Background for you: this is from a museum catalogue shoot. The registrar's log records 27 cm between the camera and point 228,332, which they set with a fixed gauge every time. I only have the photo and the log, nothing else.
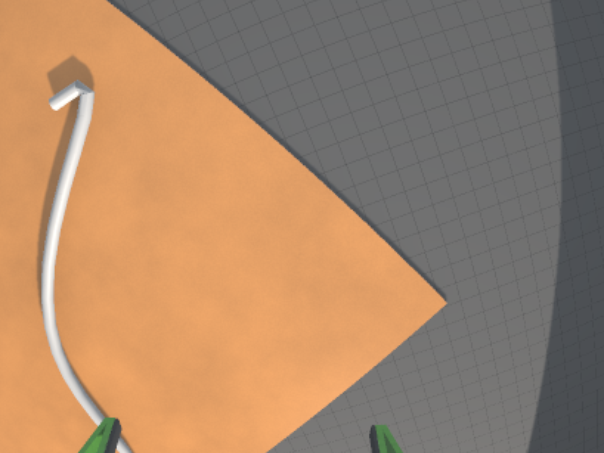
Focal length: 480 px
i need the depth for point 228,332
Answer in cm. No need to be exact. 27
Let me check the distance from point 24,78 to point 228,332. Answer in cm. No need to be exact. 19
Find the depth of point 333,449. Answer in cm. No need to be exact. 29
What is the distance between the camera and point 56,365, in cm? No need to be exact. 28
